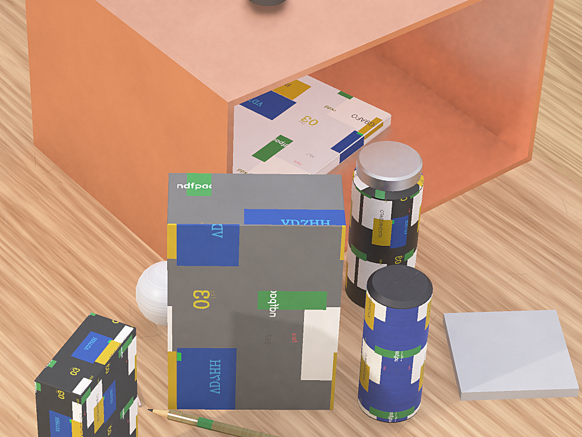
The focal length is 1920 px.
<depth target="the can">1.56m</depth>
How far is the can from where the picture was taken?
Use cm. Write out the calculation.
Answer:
Depth = 156.0 cm (your figure)
So the depth is 156.0 cm.
